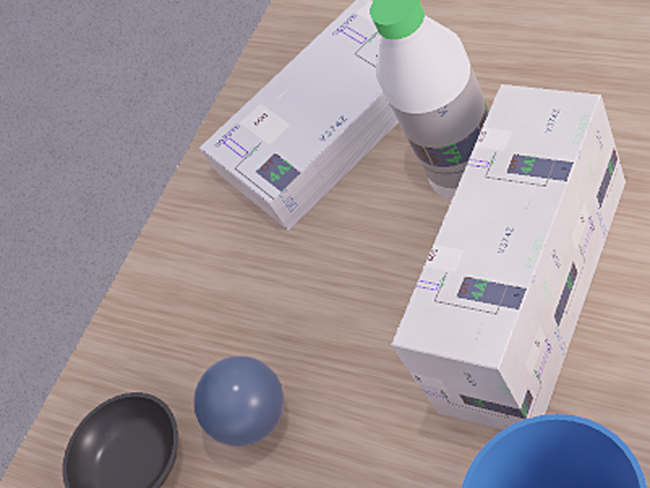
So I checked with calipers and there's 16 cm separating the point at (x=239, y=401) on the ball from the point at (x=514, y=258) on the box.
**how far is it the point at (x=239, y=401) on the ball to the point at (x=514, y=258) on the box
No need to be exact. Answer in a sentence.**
Between the point at (x=239, y=401) on the ball and the point at (x=514, y=258) on the box, the distance is 16 cm.

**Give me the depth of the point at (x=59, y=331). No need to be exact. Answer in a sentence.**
The camera is separated from the point at (x=59, y=331) by 166 cm.

